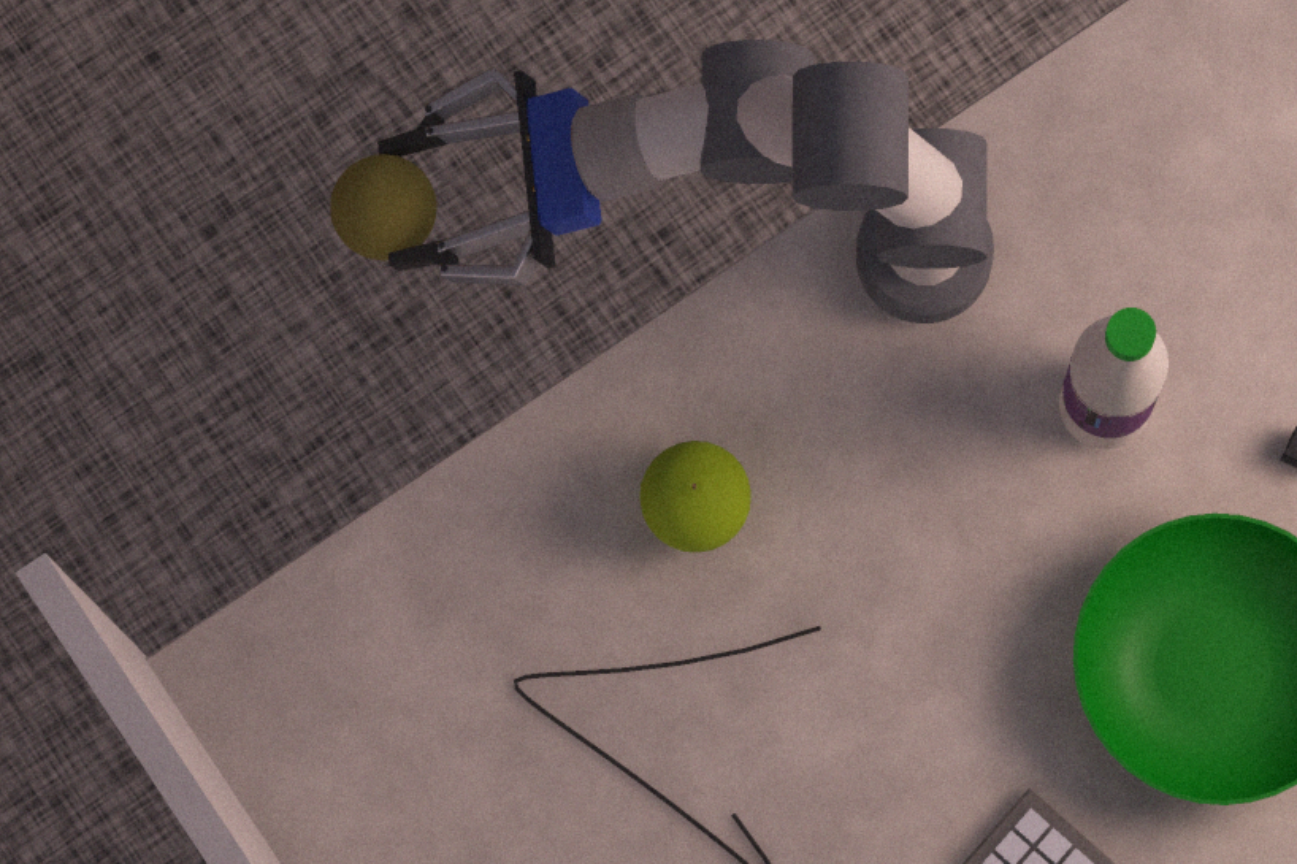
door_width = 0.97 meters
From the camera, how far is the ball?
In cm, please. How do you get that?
True size ≈ 6.4 cm
Edges: (335, 226), (429, 184)
Size in pixels = sqrt((429 - 335)^2 + (226 - 184)^2) = 103 px
Focal length ≈ 4600 px
Distance = focal length * true size / size in pixels = 4600 * 6.4 / 103 = 285.8 cm
